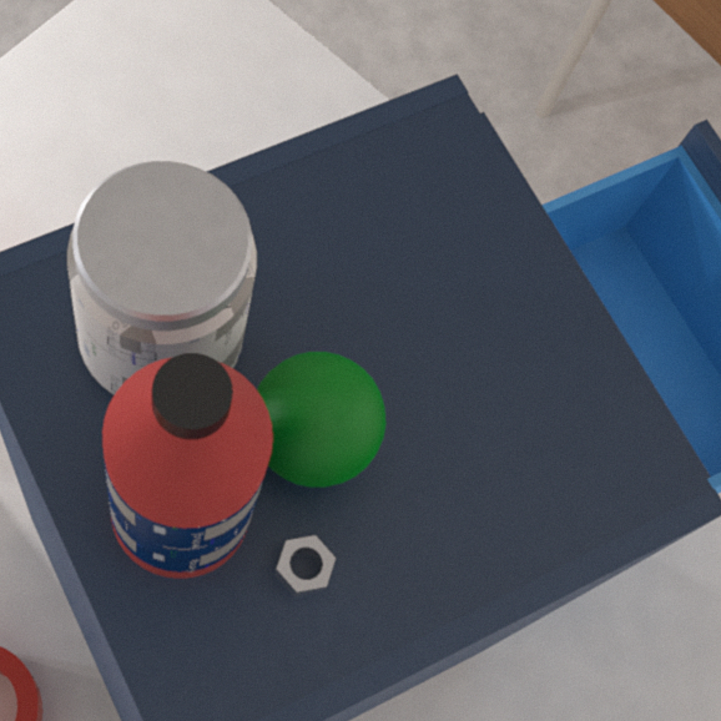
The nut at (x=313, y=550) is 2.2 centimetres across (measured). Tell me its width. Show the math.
True size = 2.2 cm (as stated)
So the width is 2.2 cm.
